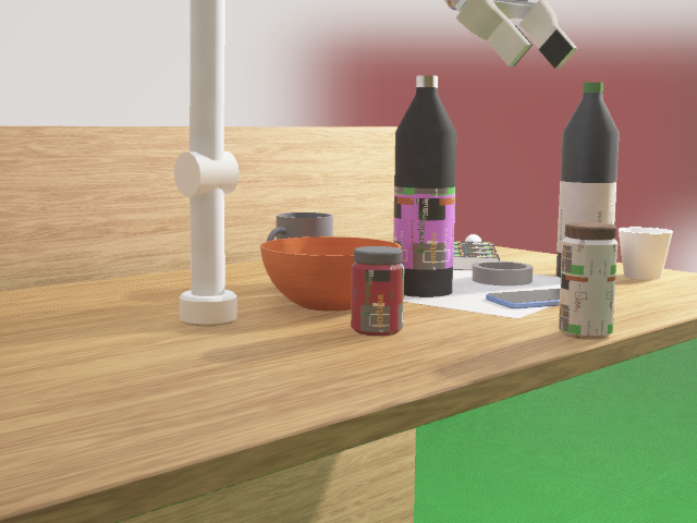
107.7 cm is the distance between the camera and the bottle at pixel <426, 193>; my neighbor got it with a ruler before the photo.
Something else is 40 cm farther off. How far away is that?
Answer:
Going by the figure you gave, it's 147.7 cm.
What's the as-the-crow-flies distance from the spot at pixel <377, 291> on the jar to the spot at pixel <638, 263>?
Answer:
50.1 cm
